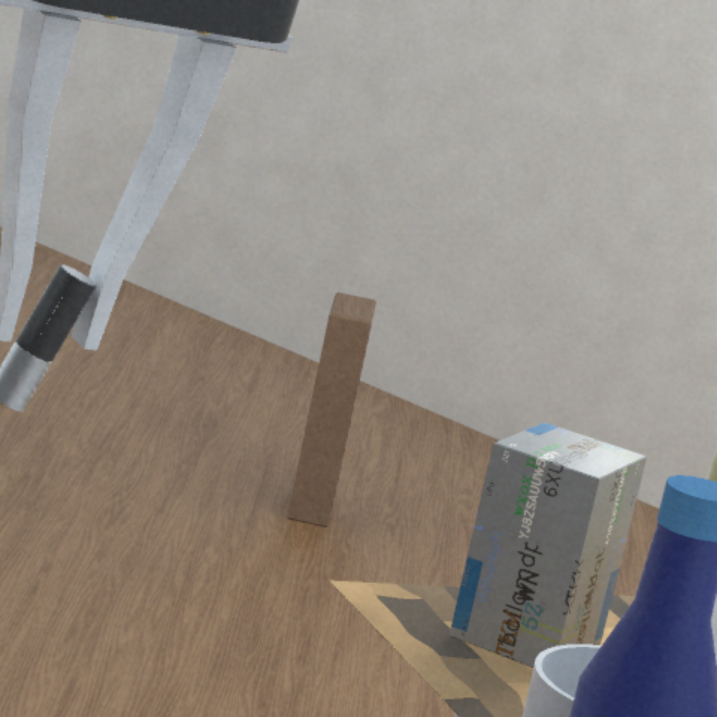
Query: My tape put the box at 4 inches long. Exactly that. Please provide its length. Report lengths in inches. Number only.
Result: 4
